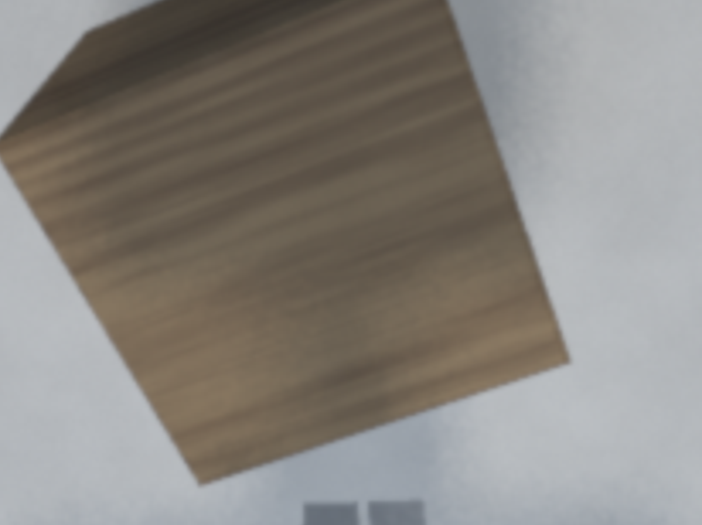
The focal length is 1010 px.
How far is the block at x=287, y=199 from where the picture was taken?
11 cm.
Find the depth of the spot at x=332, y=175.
10.9 cm.
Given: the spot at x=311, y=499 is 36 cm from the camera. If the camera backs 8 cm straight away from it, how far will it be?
44 cm.
